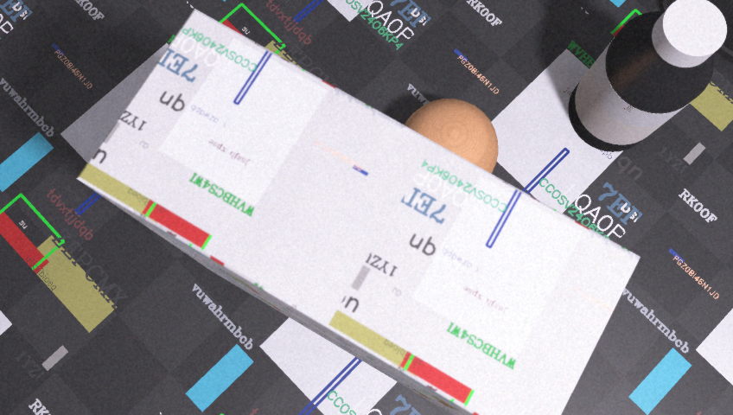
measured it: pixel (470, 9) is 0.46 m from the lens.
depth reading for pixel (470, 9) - 0.46 m.
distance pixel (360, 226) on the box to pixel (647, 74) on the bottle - 0.21 m.
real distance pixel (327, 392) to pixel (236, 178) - 0.22 m.
